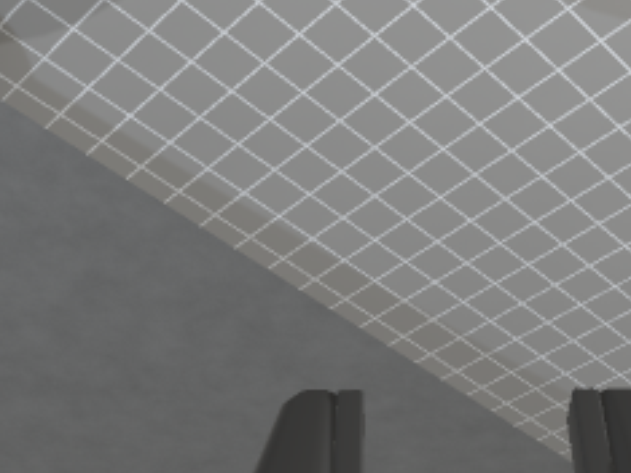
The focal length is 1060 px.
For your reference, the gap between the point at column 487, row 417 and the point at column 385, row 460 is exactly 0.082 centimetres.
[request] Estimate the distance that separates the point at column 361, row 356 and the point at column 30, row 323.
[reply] Estimated: 55.7 centimetres.
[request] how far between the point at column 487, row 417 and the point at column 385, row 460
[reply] That 0.082 centimetres doesn't fit this picture. I'd estimate 24.5 centimetres.
